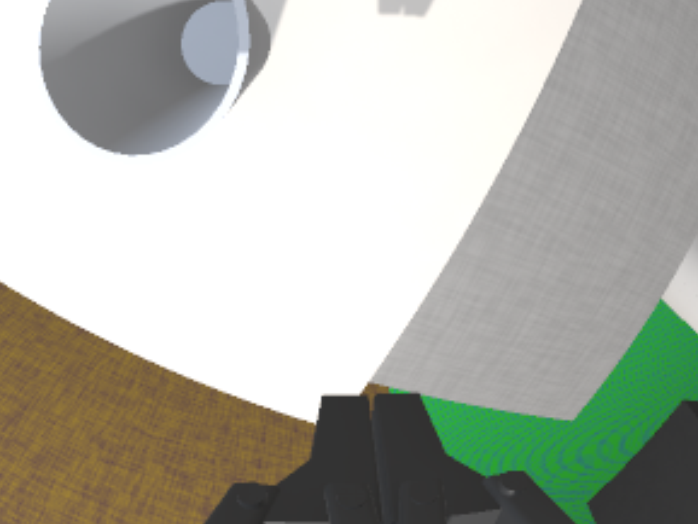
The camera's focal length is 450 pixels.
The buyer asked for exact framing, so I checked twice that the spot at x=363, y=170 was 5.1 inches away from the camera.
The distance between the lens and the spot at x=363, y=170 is 5.1 inches.
